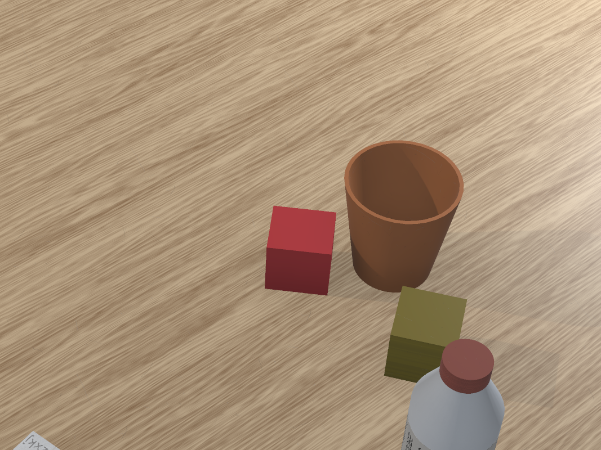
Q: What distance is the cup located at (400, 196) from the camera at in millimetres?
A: approximately 990 mm
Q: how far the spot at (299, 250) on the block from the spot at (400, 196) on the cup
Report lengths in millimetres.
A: approximately 101 mm
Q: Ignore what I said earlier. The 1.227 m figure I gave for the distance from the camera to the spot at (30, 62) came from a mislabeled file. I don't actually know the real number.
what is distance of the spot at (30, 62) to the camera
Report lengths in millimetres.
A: approximately 1140 mm
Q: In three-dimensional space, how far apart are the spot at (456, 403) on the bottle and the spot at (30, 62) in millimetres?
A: approximately 562 mm
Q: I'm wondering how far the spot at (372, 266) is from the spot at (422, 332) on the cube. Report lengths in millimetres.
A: approximately 85 mm
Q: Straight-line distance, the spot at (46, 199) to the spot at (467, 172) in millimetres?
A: approximately 342 mm
